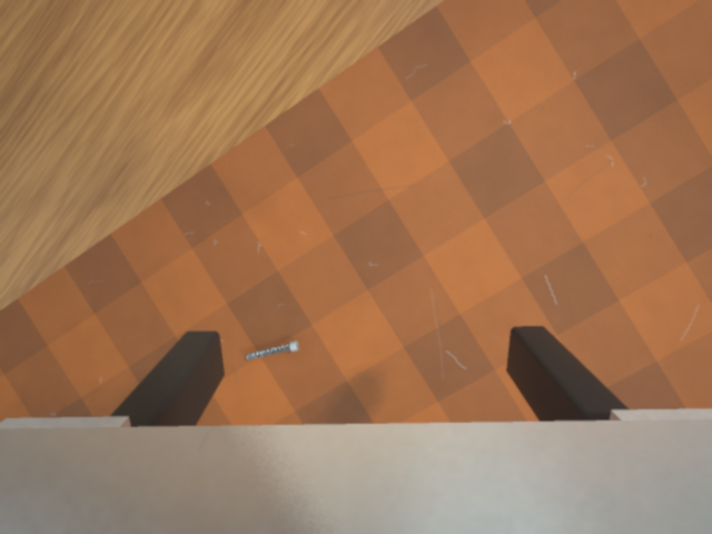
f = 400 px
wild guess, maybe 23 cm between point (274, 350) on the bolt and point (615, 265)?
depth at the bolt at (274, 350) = 17.7 cm
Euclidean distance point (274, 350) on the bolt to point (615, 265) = 14.7 cm
